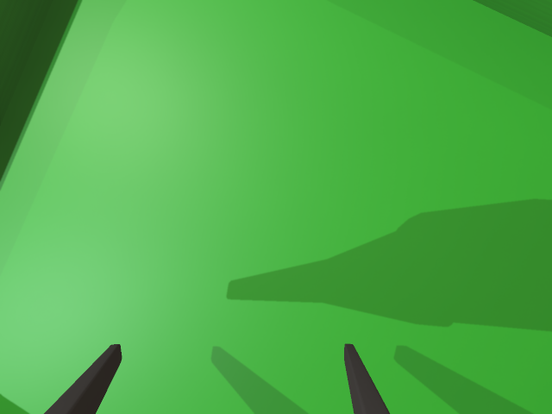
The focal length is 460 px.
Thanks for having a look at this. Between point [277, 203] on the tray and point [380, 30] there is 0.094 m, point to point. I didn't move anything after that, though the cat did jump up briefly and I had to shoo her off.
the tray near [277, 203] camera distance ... 0.224 m.
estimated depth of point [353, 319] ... 0.222 m.
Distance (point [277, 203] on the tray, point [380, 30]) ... 0.094 m.
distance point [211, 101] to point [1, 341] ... 0.179 m.
